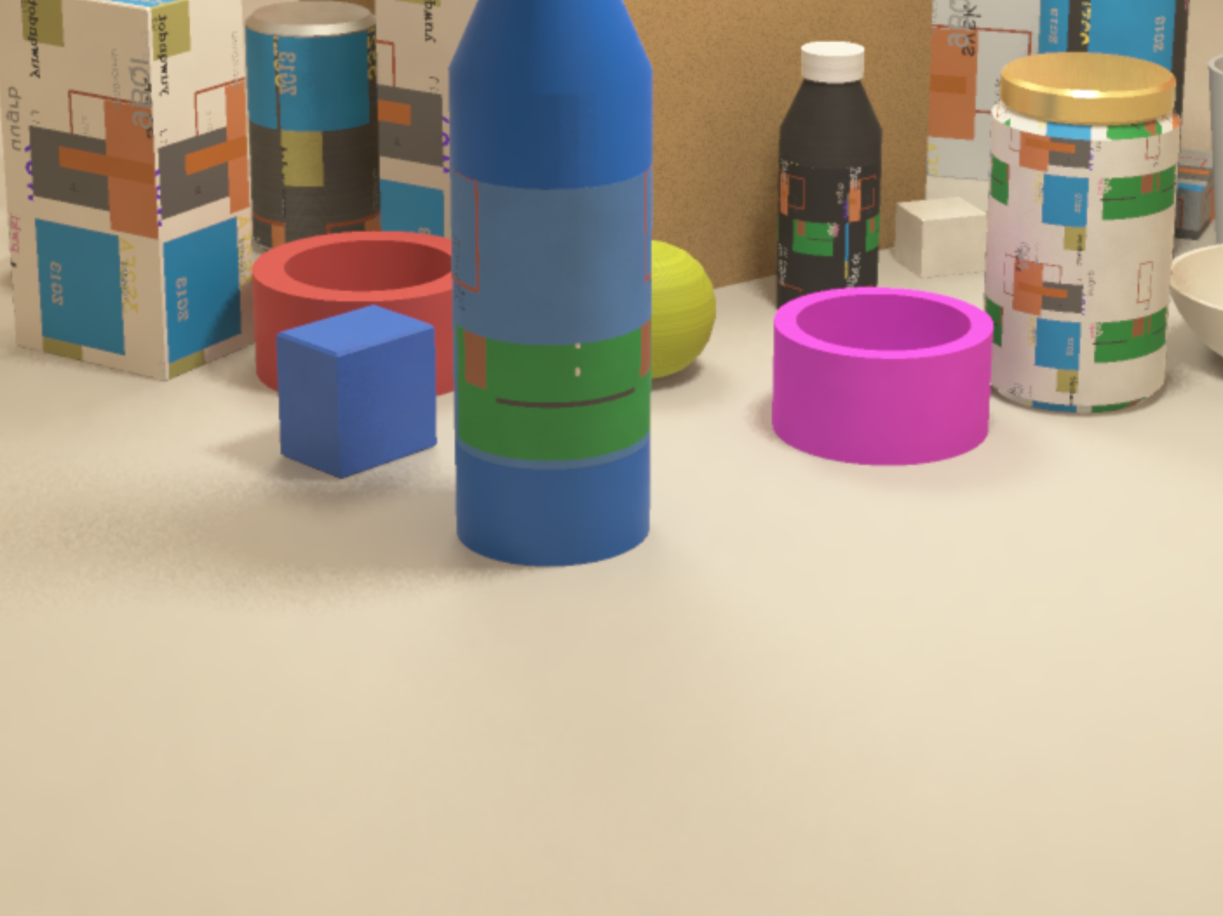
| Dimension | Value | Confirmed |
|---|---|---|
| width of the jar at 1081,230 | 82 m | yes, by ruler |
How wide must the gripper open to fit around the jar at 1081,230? Roughly 82mm. The 82 m figure must have the wrong number or unit.
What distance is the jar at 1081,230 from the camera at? That's 1204mm.
